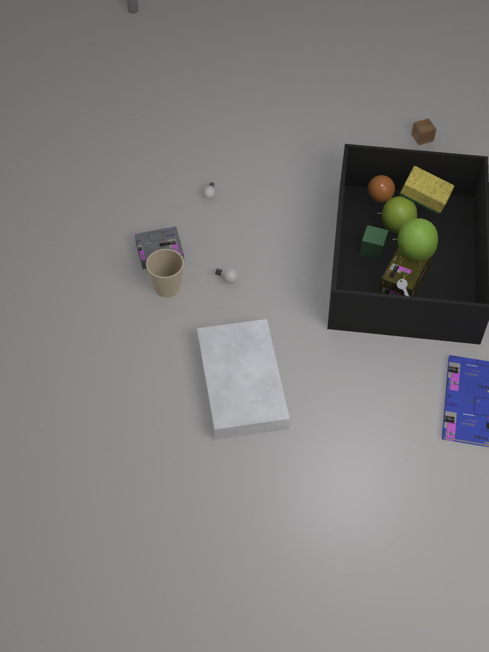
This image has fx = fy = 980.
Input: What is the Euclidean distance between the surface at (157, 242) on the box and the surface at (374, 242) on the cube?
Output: Approximately 0.45 metres.
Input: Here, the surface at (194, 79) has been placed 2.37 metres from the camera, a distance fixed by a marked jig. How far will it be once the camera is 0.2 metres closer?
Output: That would be 2.17 metres.
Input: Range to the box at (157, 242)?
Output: Depth: 2.03 metres.
